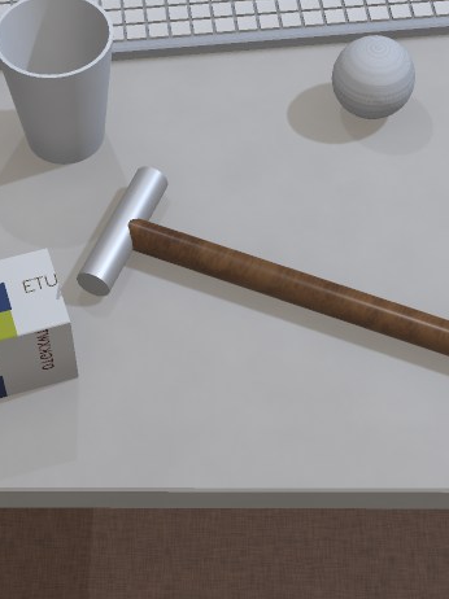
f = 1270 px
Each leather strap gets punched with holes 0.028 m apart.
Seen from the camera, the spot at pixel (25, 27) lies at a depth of 0.98 m.
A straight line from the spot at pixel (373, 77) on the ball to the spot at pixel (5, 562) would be 0.961 m long.
